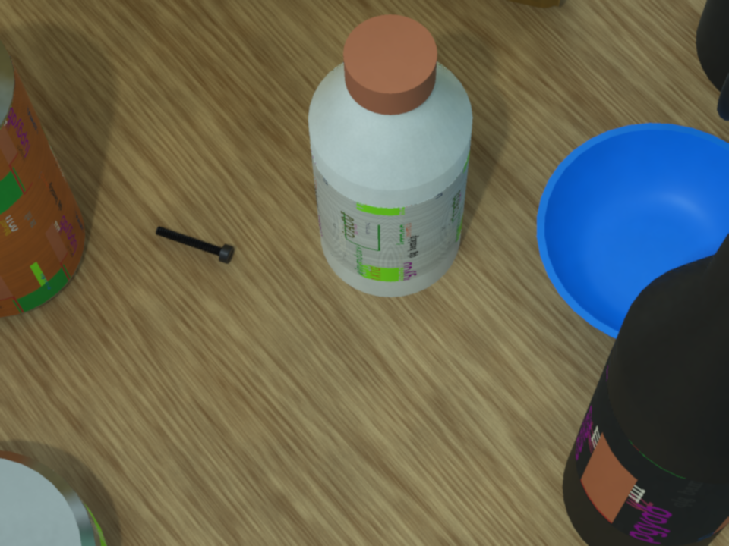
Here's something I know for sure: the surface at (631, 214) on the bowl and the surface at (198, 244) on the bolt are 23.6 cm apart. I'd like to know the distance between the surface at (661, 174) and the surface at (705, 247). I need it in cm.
4.7 centimeters
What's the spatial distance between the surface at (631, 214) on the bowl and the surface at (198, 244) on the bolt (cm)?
23.6 centimeters
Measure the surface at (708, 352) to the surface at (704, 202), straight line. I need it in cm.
28.7 centimeters
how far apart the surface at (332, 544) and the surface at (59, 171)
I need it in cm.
23.2 centimeters
